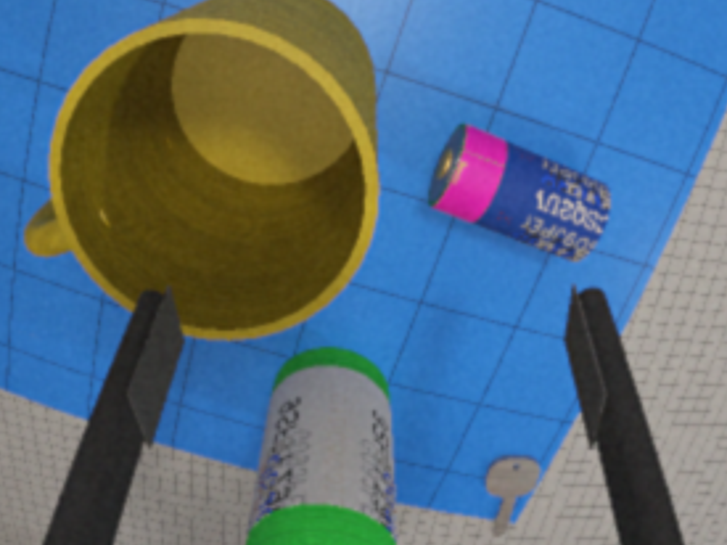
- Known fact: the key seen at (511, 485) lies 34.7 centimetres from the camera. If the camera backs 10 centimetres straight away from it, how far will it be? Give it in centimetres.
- Going by the figure you gave, it's 44.7 centimetres.
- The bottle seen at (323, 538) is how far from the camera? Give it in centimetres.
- The bottle seen at (323, 538) is at a depth of 21.4 centimetres.
